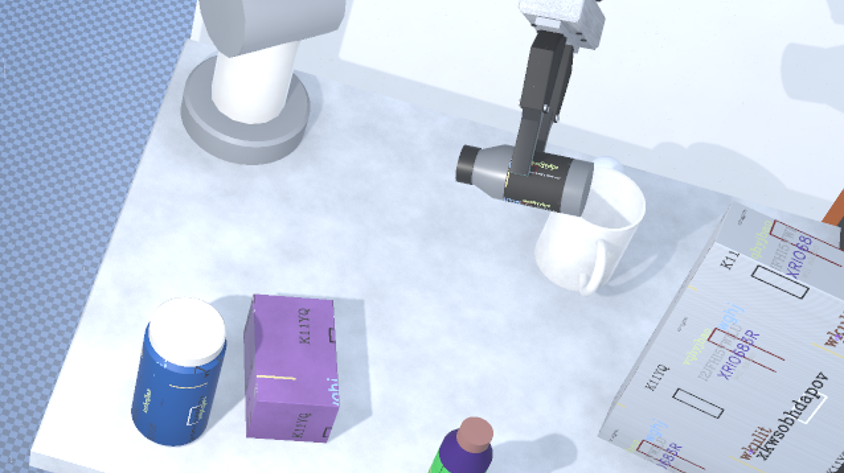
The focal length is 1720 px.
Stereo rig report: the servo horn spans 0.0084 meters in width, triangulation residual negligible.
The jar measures 0.07 meters across.
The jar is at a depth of 1.48 meters.
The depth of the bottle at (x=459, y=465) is 1.52 meters.
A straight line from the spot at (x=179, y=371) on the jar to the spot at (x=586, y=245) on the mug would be 0.47 meters long.
